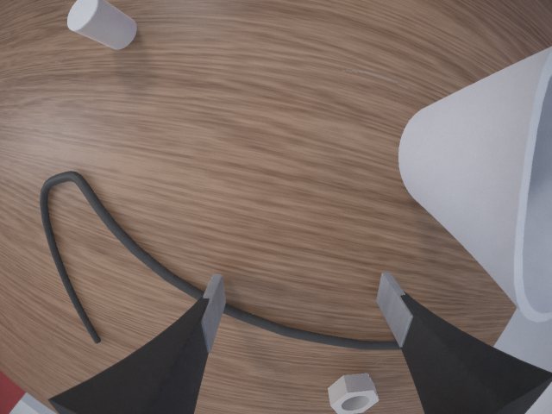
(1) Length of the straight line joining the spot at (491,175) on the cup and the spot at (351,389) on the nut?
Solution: 163 mm.
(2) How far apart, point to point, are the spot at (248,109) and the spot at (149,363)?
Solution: 109 mm.
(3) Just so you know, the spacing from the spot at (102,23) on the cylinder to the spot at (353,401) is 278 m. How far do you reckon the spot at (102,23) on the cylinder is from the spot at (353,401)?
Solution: It looks closer to 278 mm, so I'd double-check that 278 m.
